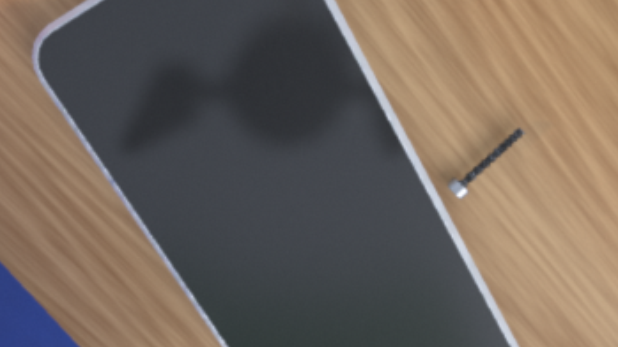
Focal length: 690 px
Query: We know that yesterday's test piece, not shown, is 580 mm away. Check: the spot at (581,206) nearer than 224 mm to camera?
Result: Yes.
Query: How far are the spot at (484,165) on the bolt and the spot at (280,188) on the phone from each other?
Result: ~54 mm.
